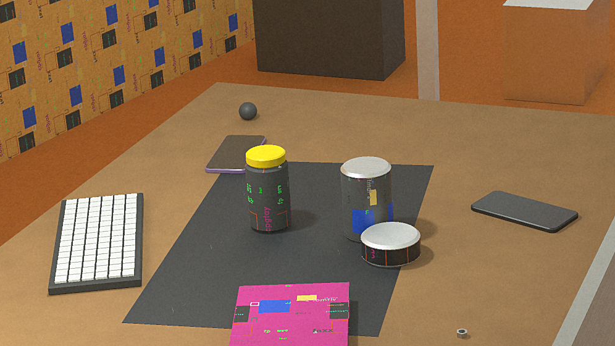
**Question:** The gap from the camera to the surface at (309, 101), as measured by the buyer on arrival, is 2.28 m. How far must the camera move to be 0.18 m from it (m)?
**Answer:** 2.1 m.

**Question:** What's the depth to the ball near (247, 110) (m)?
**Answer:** Approximately 2.2 m.

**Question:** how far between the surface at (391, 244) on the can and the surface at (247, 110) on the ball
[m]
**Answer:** Approximately 0.56 m.

